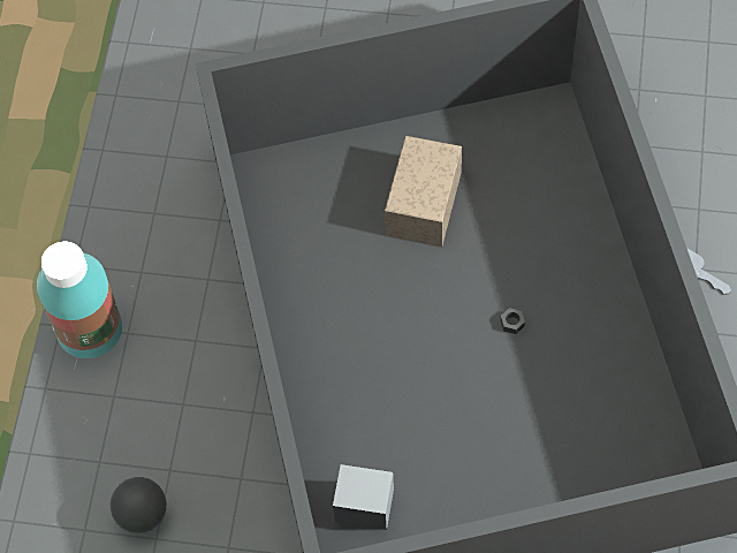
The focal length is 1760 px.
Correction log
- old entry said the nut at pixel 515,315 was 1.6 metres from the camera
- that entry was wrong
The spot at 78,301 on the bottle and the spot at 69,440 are 0.1 metres apart.
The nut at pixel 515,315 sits 1.3 metres from the camera.
